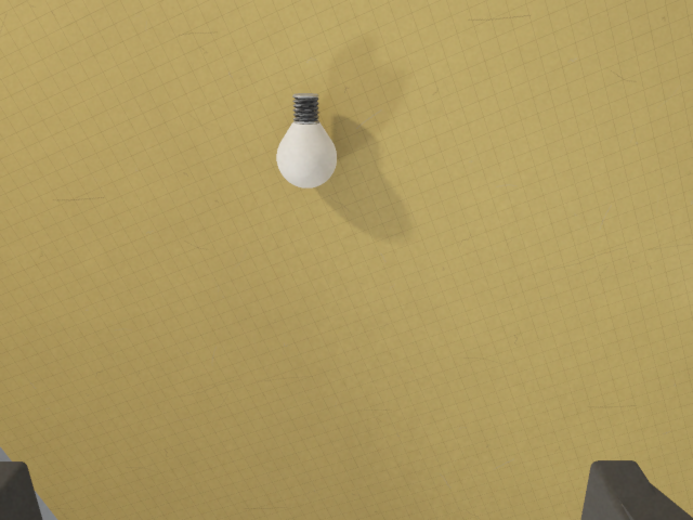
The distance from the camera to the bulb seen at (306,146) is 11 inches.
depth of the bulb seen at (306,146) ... 11 inches
